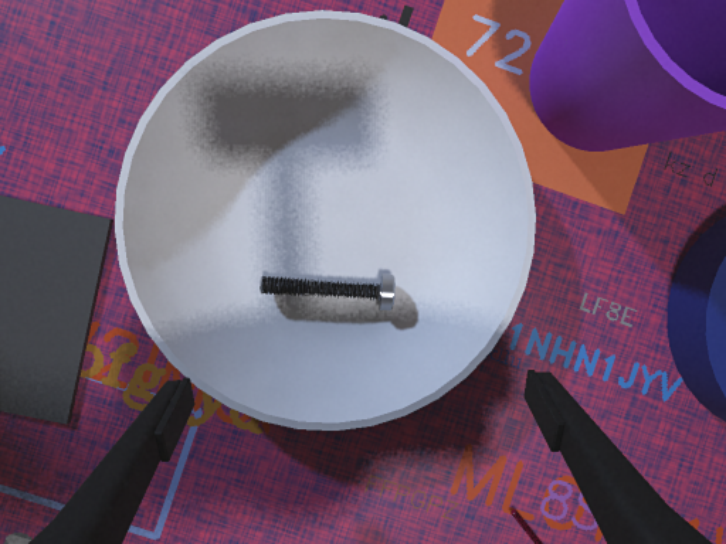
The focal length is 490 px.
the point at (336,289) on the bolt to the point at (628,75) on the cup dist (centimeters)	12.4
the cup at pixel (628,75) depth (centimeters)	14.1
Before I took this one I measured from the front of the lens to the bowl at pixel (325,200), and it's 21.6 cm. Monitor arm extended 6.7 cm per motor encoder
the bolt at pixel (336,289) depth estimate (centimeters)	20.7
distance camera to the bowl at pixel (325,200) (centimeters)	21.6
